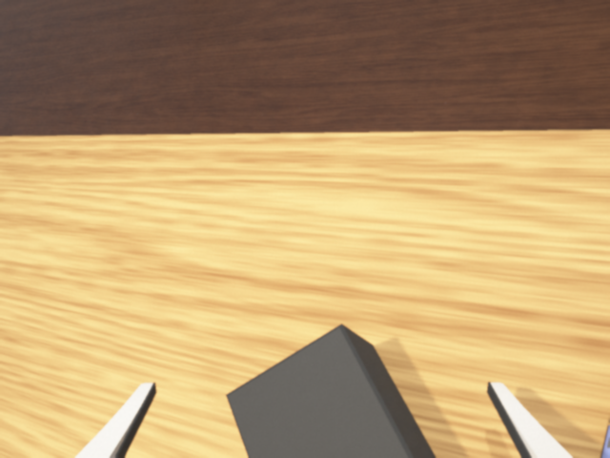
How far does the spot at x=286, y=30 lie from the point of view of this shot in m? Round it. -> 1.51 metres
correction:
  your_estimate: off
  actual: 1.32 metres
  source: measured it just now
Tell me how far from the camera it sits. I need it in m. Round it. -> 1.32 metres
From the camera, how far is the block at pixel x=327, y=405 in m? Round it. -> 0.13 metres
